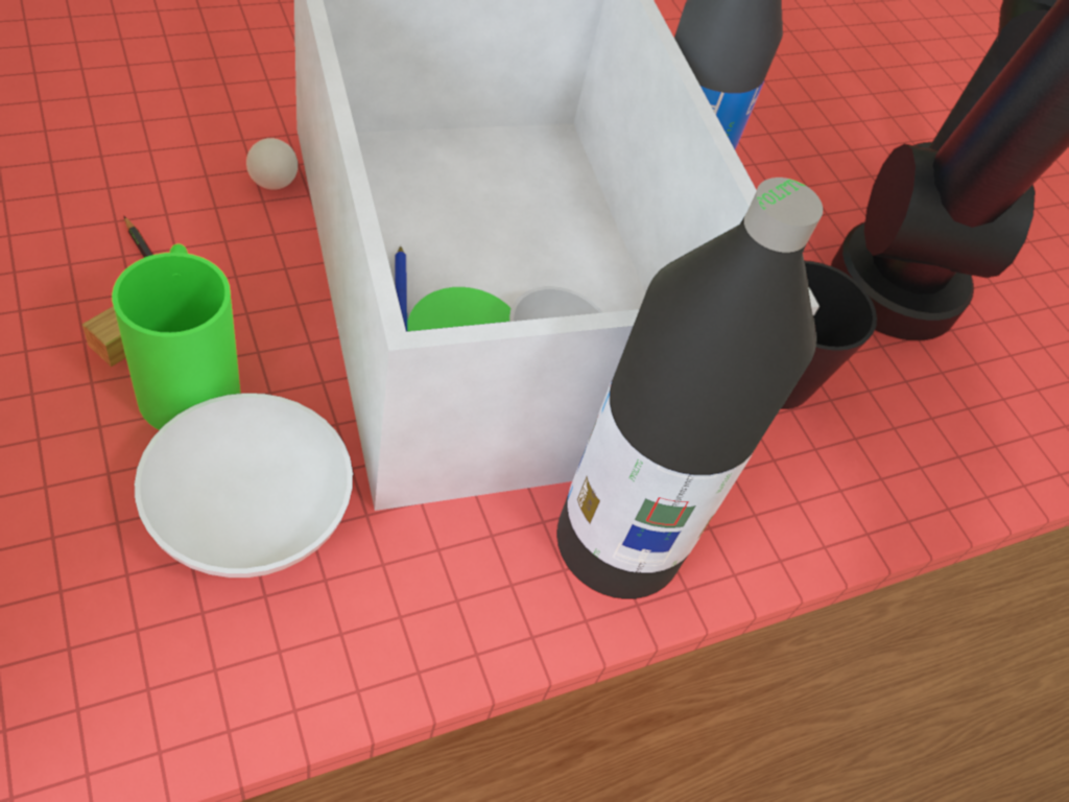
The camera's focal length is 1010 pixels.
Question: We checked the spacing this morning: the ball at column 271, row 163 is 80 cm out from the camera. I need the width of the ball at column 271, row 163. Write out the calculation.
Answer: Depth: about 80.0 cm (given)
Opposite edges: (246, 164), (297, 164)
Size in the image = 297 - 246 = 51 px
Real size = depth * size in the image / focal length = 80.0 * 51 / 1010 = 4.0 cm
